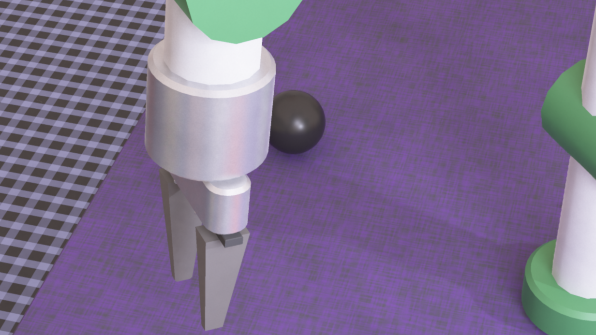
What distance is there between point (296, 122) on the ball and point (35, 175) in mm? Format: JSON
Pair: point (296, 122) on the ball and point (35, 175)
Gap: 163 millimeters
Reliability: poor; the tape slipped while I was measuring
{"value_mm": 1271}
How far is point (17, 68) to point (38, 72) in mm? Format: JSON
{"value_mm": 43}
